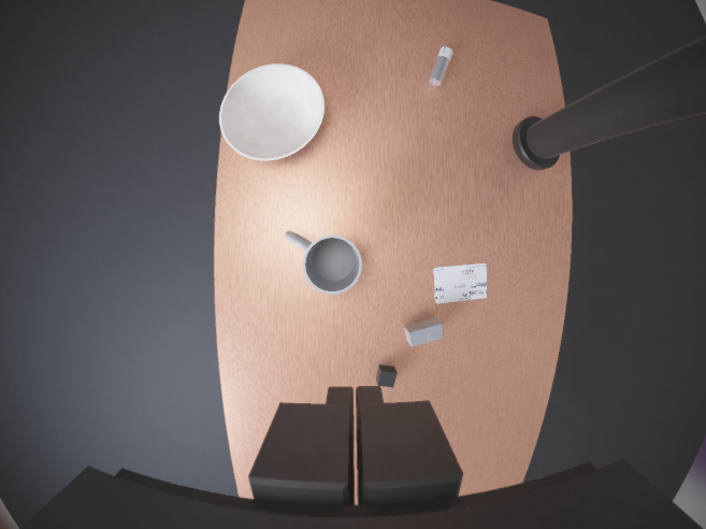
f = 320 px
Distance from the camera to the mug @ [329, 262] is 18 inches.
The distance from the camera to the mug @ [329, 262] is 18 inches.
